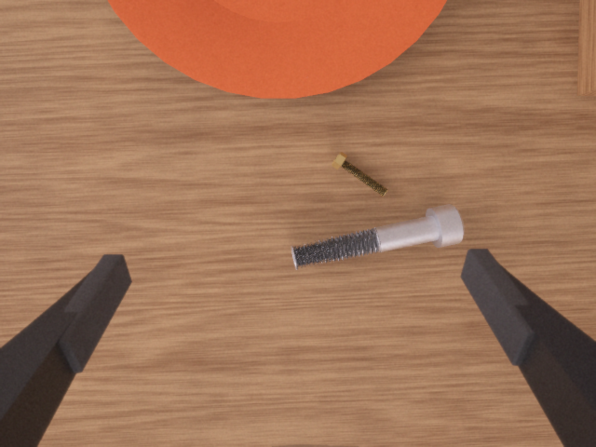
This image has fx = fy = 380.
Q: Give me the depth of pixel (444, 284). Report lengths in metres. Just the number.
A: 0.245
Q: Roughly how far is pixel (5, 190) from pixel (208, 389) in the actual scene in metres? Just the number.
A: 0.182
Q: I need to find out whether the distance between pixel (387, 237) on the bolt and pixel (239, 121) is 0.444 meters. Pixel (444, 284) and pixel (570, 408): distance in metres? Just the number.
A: 0.177
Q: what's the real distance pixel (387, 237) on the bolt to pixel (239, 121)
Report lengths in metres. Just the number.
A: 0.117
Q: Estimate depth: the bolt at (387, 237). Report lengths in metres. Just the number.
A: 0.222
